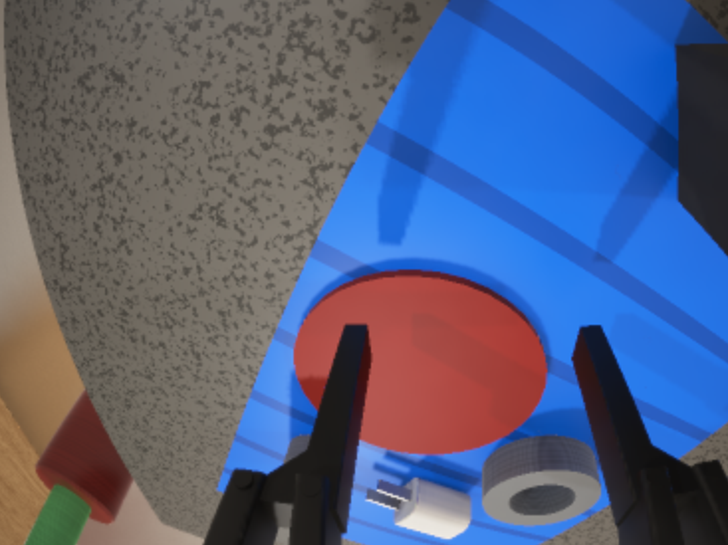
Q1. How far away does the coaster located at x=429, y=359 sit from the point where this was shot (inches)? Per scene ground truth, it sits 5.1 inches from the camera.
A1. 5.1

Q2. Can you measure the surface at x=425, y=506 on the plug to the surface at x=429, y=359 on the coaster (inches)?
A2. 2.9

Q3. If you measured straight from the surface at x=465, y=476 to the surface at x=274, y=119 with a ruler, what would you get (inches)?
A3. 5.9

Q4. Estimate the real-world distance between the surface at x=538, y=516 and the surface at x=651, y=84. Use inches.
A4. 6.3

